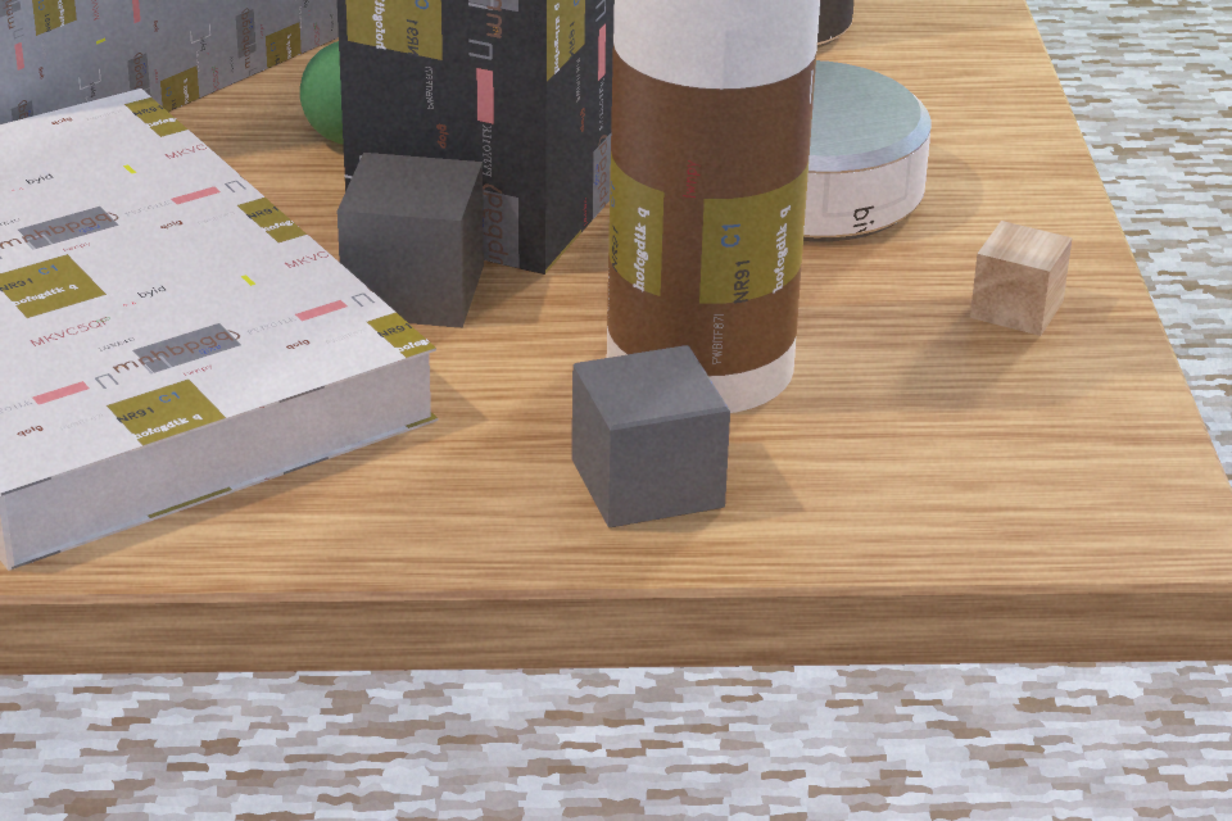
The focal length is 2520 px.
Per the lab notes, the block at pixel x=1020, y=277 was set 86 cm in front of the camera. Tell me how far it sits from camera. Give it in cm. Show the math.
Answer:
Distance from the camera ~ 86.0 cm (your figure)
So the depth is 86.0 cm.
